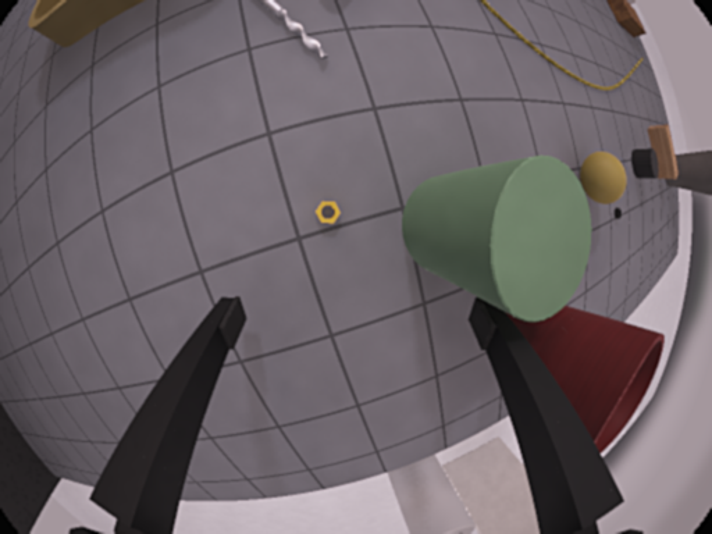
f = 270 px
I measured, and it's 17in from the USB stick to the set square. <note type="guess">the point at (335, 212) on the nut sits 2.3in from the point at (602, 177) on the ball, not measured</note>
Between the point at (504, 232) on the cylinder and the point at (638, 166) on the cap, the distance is 11.6in.
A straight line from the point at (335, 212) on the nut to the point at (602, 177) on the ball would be 7.1in long.
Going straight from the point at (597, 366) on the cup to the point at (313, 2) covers 8.8in.
